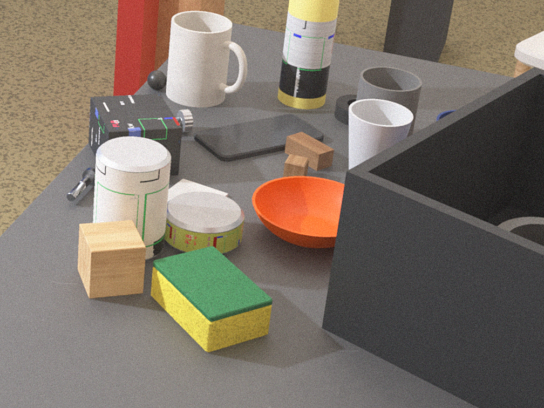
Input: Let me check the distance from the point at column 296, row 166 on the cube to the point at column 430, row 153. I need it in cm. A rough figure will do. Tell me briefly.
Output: Estimated: 26 centimetres.
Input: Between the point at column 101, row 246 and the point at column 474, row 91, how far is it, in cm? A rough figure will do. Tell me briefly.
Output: Approximately 76 centimetres.
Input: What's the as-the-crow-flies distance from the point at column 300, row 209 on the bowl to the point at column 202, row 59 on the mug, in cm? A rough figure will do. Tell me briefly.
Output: Around 30 centimetres, point to point.
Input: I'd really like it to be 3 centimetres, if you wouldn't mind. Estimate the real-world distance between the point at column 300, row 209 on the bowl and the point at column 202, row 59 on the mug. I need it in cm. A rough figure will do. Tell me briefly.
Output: approx 30 centimetres
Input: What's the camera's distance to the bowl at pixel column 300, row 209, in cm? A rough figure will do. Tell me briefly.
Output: About 136 centimetres from the camera.
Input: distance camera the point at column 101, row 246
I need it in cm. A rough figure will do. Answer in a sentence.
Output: That's 116 centimetres.
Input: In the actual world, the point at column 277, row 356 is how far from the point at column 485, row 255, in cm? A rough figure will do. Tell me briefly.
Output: About 22 centimetres apart.
